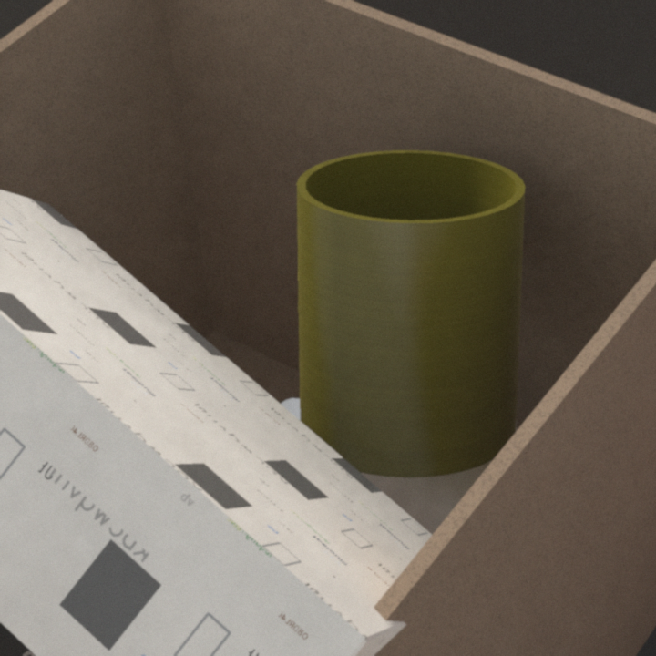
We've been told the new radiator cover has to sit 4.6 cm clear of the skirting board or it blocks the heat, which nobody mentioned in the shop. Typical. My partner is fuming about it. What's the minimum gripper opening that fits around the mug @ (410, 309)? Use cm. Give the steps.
Distance from the camera ≈ 61.8 cm
Opposite edges: (299, 313), (519, 313)
Apparent size = 519 - 299 = 220 px
Focal length ≈ 1790 px
Actual size = distance from the camera · apparent size / focal length = 61.8 · 220 / 1790 = 7.6 cm
